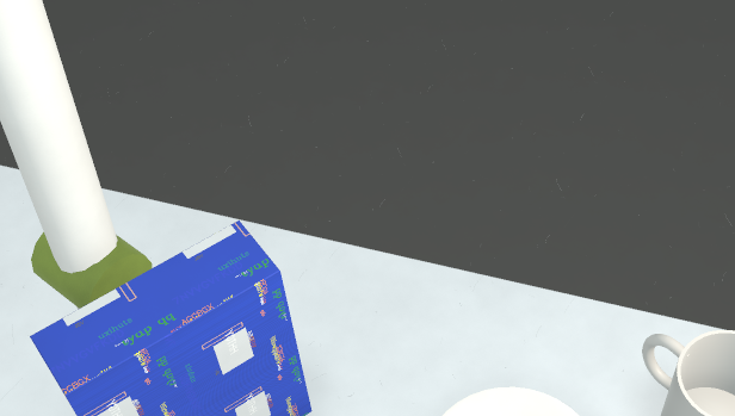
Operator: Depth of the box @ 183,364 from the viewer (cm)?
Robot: The camera is 76.9 cm from the box @ 183,364.
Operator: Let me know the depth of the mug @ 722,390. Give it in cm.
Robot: I'd estimate 91 cm.
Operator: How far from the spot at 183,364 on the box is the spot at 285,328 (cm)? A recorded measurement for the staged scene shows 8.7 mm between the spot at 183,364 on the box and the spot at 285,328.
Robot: 8.7 mm can't be right. It looks like about 8.7 cm.
